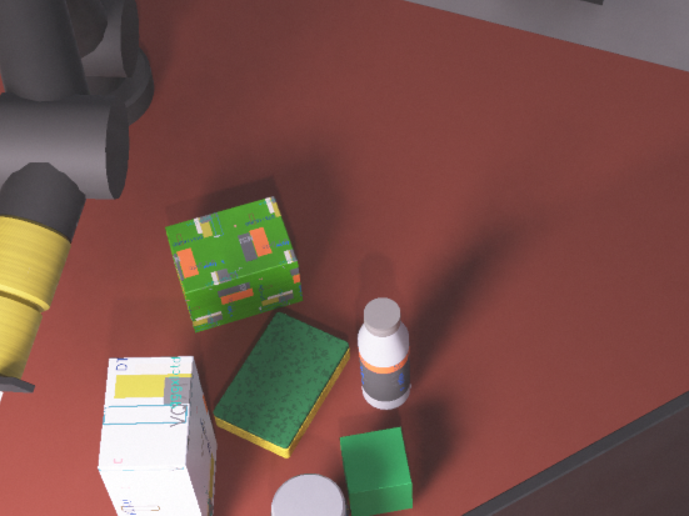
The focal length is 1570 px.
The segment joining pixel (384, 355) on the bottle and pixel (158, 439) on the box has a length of 208 mm.
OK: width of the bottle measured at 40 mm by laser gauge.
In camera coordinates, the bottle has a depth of 1243 mm.
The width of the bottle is 40 mm.
